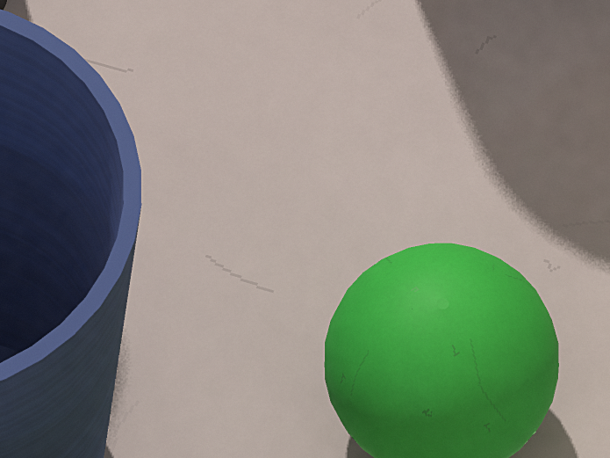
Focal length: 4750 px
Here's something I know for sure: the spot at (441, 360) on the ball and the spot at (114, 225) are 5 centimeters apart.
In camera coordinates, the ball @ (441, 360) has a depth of 61 centimeters.
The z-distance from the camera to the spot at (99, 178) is 59 centimeters.
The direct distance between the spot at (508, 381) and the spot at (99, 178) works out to 6 centimeters.
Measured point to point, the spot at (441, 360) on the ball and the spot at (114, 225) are 5 centimeters apart.
